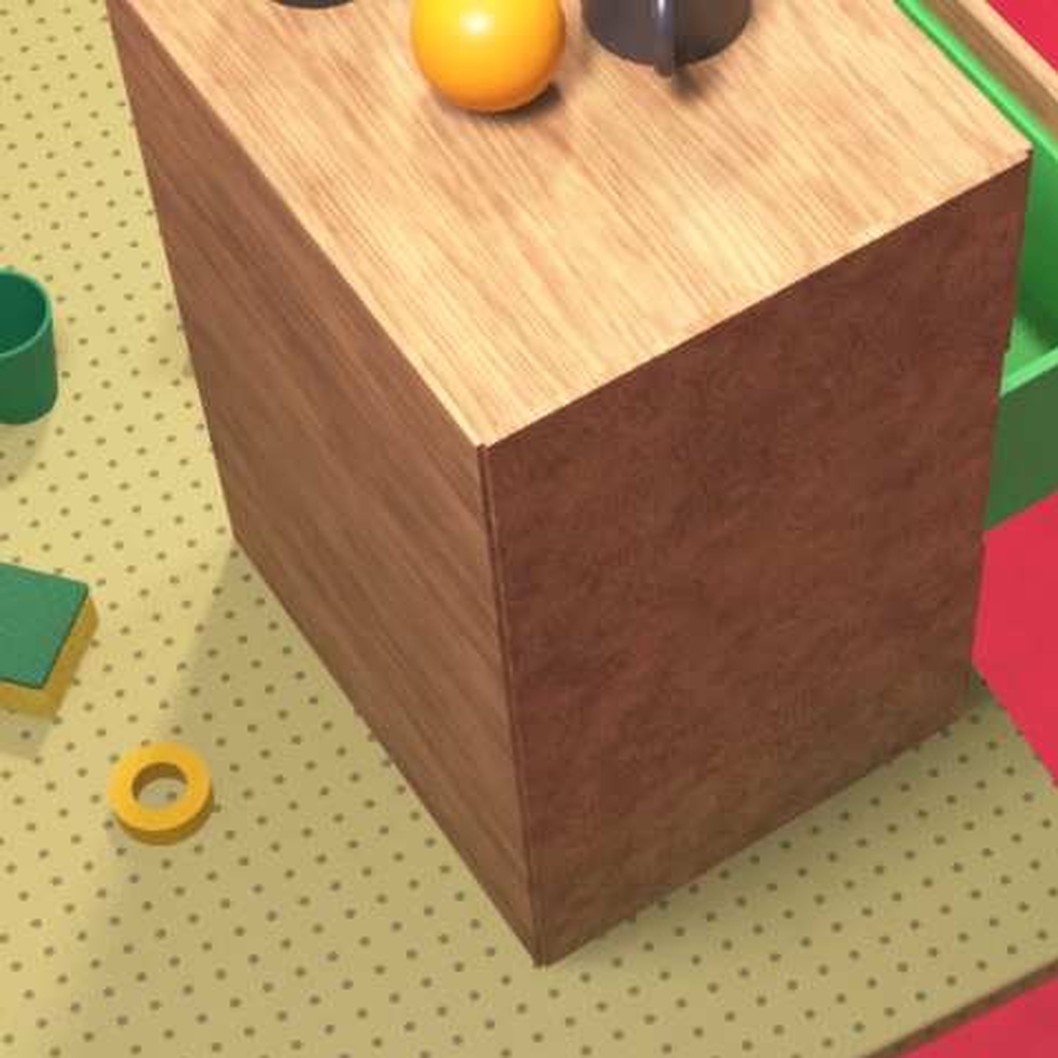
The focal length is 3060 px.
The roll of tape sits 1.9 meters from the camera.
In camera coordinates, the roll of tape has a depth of 1.9 meters.
